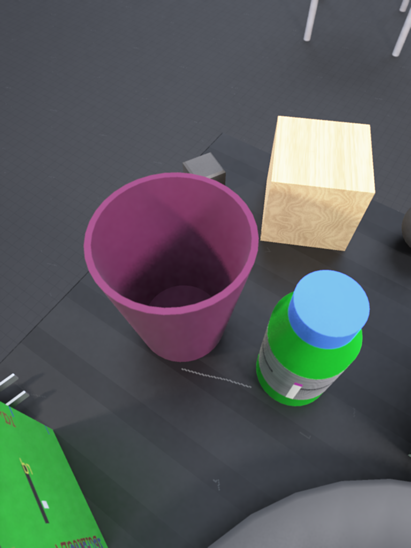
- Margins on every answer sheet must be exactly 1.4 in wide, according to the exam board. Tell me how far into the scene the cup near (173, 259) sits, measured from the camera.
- Approx. 9.5 in
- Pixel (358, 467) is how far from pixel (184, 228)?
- Approx. 6.2 in
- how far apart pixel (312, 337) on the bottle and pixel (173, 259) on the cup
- Approx. 4.2 in
